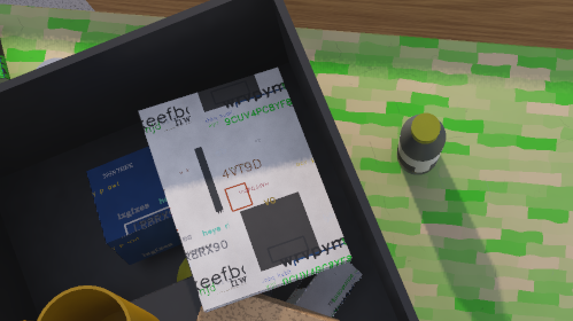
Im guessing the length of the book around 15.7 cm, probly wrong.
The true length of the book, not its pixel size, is 22 cm.
